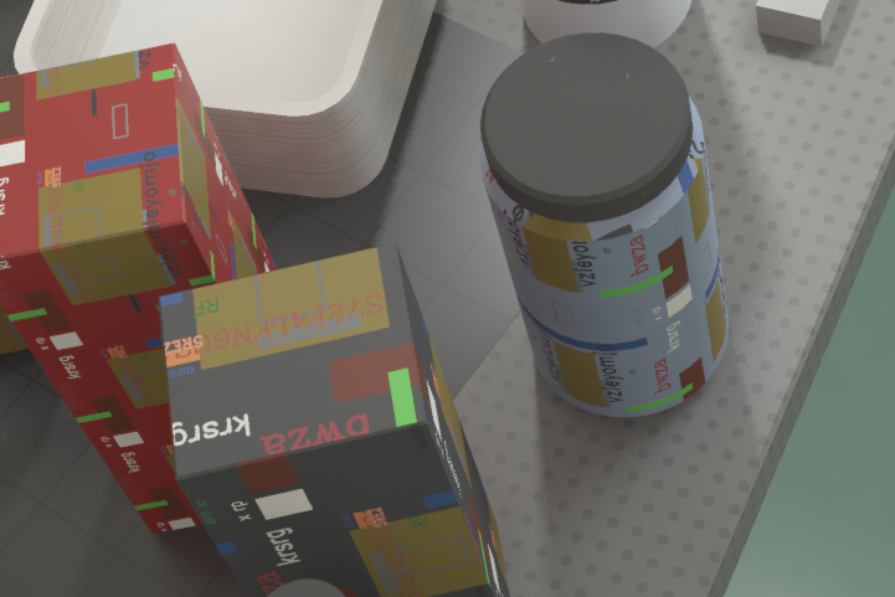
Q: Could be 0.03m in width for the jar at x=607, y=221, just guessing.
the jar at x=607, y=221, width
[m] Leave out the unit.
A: 0.076
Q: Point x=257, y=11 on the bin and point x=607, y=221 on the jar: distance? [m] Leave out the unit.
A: 0.305
